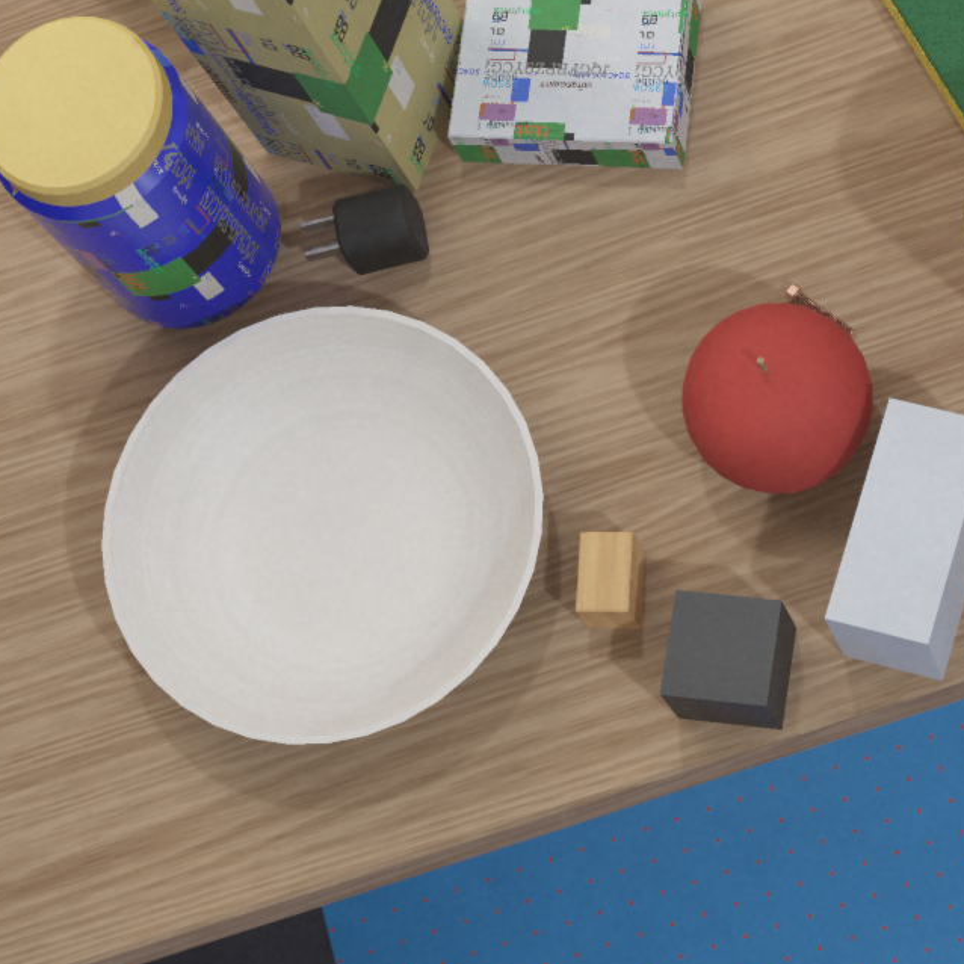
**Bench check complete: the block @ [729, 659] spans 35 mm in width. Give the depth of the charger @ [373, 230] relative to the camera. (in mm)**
About 892 mm.

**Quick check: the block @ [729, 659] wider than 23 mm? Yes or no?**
Yes.

